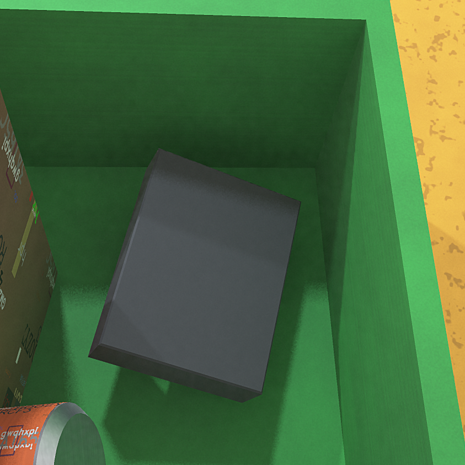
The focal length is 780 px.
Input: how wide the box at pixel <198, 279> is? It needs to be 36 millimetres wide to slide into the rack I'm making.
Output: 71 millimetres
